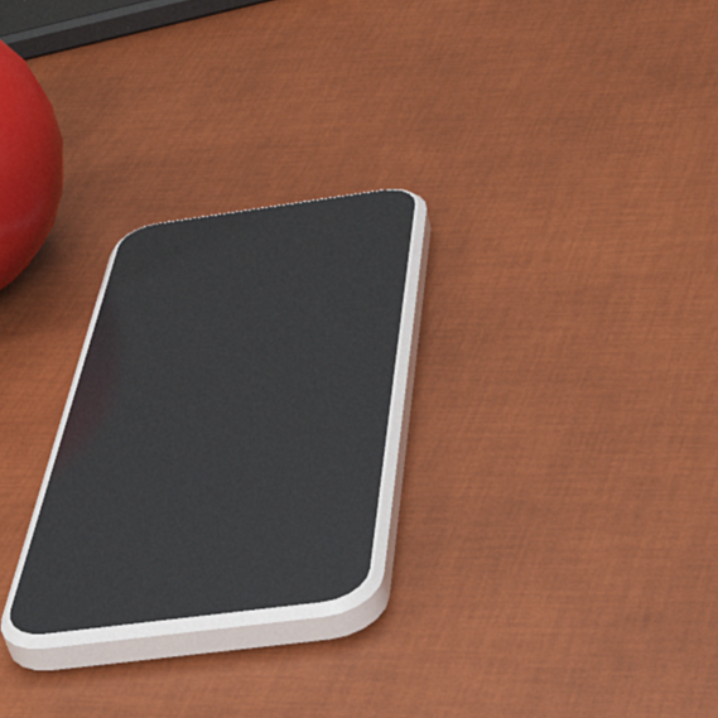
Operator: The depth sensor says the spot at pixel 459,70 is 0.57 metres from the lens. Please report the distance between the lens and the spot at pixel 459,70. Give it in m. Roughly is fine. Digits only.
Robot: 0.57
